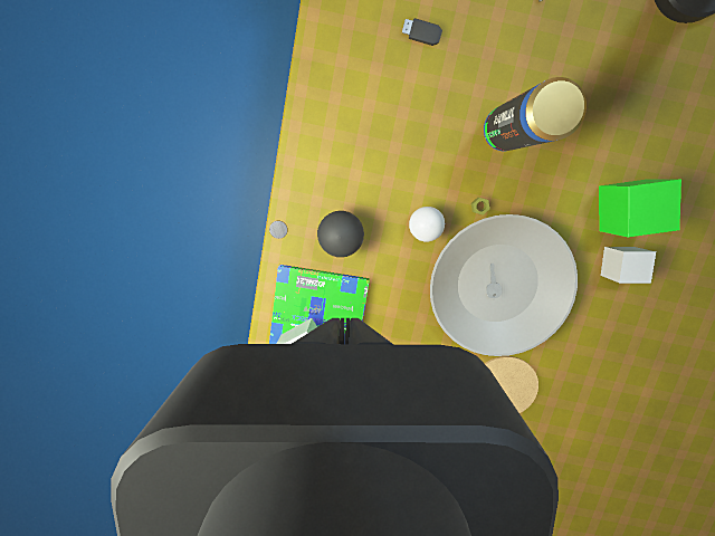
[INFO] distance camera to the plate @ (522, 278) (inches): 20
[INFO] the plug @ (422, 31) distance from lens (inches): 18
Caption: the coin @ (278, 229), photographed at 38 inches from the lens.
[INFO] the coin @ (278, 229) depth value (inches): 38
